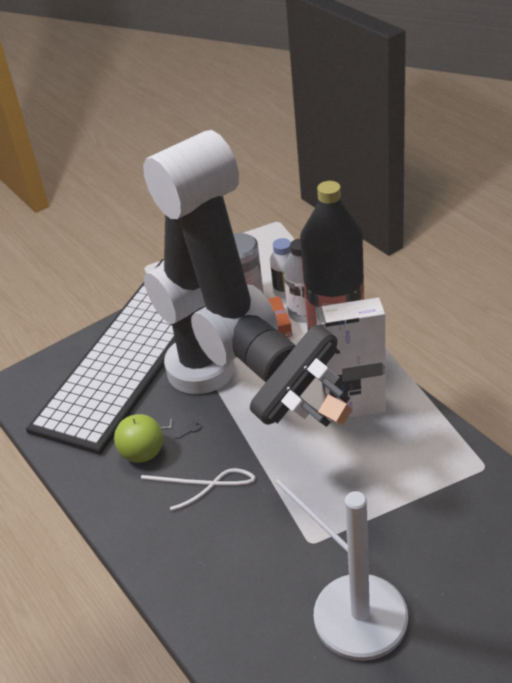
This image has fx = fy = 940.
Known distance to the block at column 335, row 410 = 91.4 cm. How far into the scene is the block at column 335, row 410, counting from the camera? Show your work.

Depth ~ 91.4 cm, as given
Answer: 91.4 cm
